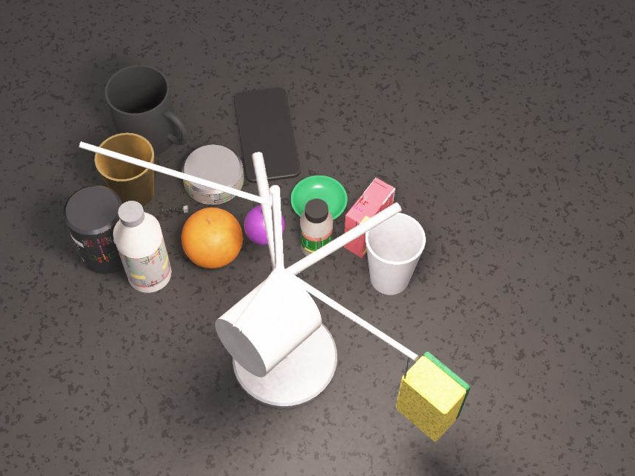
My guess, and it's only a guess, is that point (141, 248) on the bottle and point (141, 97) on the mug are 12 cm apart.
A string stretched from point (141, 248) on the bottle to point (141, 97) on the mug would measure 31.4 cm.
